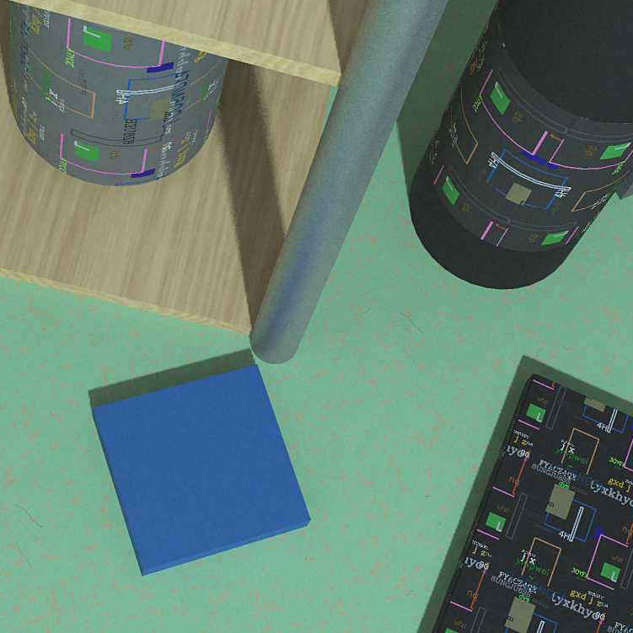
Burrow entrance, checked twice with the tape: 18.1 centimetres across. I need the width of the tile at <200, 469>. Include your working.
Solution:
Depth ≈ 65.8 cm
Endpoints: (116, 492), (283, 441)
Apparent size = √((283 − 116)² + (492 − 441)²) = 175 px
Focal length ≈ 1700 px
Real size = depth × apparent size / focal length = 65.8 × 175 / 1700 = 6.8 cm
